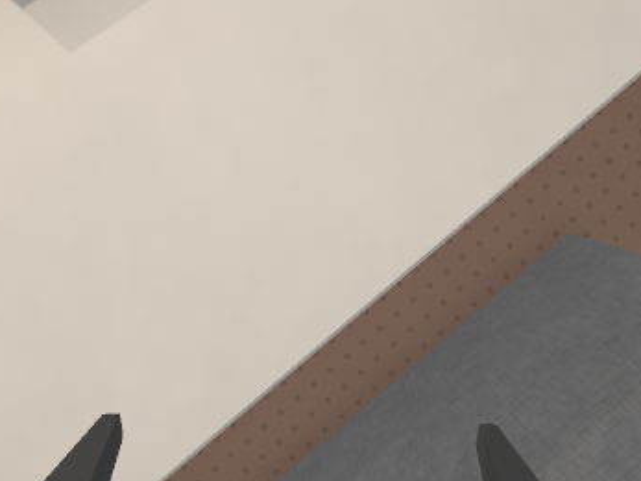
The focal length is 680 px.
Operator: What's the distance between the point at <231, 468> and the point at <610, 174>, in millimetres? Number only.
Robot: 675
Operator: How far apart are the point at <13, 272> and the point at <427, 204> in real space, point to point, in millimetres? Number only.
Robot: 165
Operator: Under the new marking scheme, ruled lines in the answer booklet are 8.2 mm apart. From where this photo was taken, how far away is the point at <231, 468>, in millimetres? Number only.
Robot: 989
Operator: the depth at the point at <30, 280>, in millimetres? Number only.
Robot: 266
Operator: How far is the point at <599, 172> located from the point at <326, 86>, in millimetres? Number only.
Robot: 808
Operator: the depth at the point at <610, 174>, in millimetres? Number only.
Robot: 973
